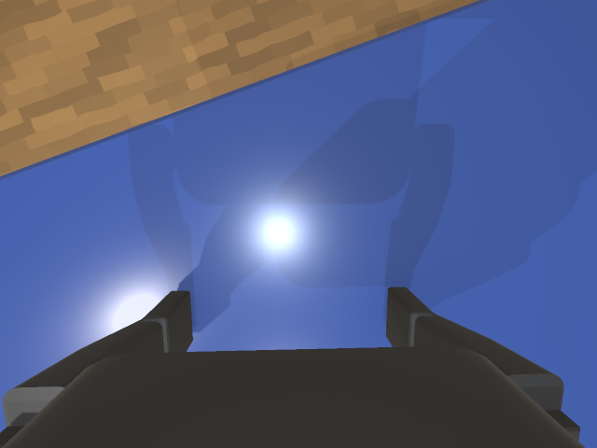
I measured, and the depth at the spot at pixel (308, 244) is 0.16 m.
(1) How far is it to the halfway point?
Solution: 0.08 m
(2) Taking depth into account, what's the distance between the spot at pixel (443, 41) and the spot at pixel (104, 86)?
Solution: 1.246 m
